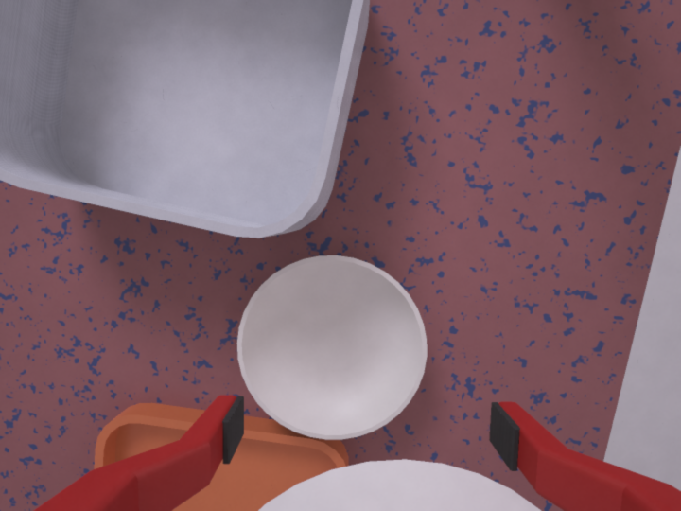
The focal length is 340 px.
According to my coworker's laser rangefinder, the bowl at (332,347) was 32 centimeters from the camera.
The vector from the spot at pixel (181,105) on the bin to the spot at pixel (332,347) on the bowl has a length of 26 centimeters.
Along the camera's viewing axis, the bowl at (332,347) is 32 centimeters out.
